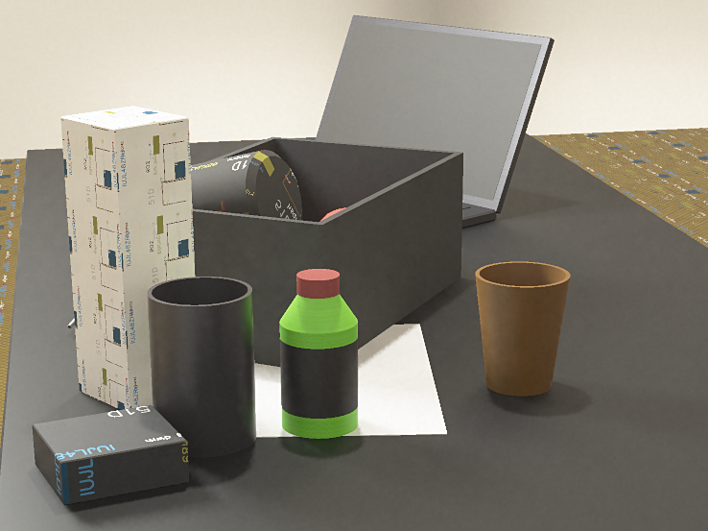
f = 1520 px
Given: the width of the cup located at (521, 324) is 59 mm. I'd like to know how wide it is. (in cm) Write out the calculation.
Actual span = 5.9 cm (given)
Answer: 5.9 cm
